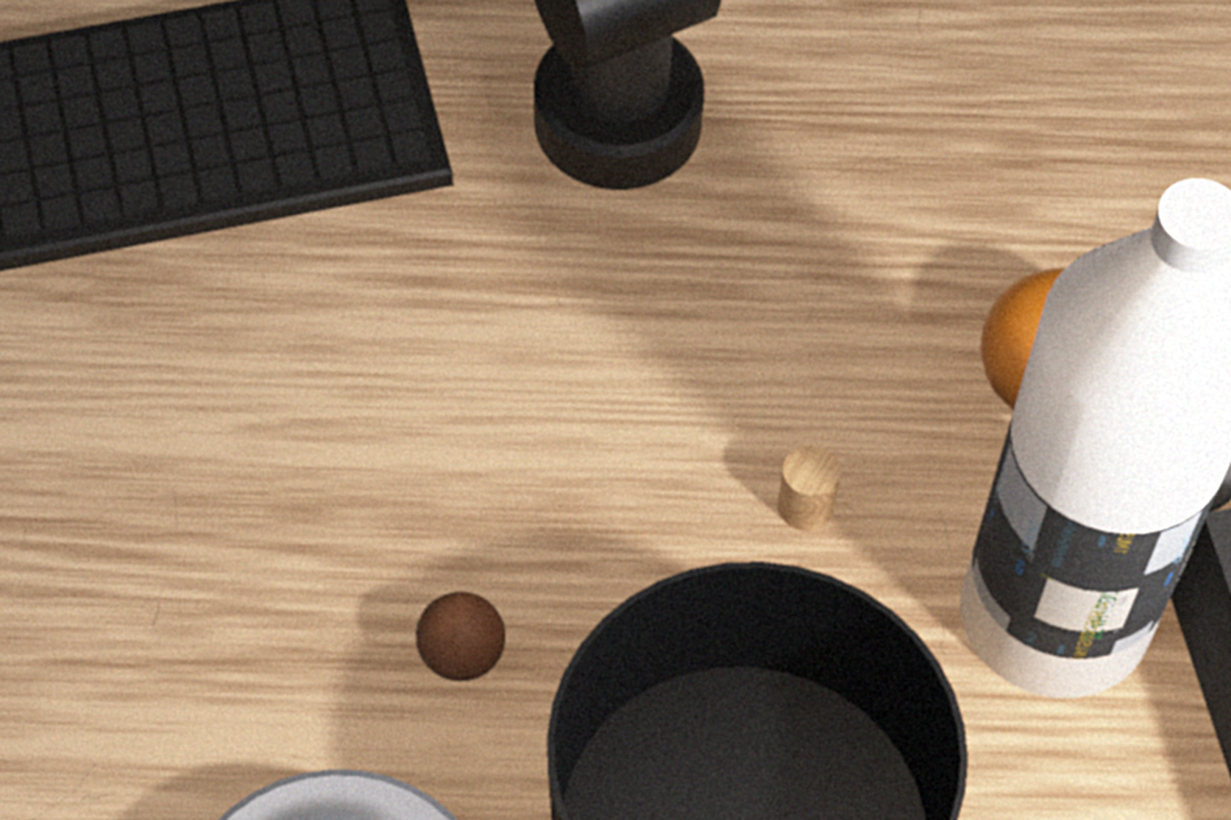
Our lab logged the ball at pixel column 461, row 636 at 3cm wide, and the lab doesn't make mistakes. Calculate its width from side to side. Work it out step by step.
Real size = 3.0 cm (from the question)
Answer: 3.0 cm
